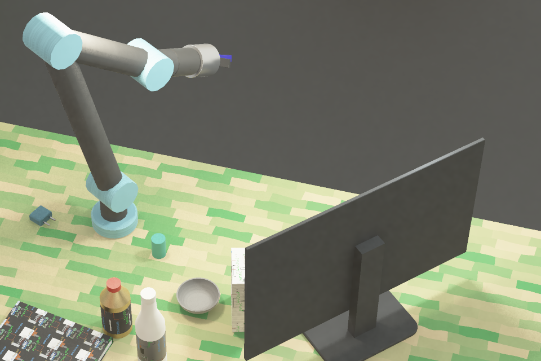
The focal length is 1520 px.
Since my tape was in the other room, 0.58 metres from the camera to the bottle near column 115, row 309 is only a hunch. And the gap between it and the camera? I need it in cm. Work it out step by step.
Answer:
True size: about 6.1 cm
Opposite edges: (101, 309), (130, 306)
Apparent size = sqrt((130 - 101)^2 + (309 - 306)^2) = 29 px
Distance = focal length * true size / apparent size = 1520 * 6.1 / 29 = 319.7 cm
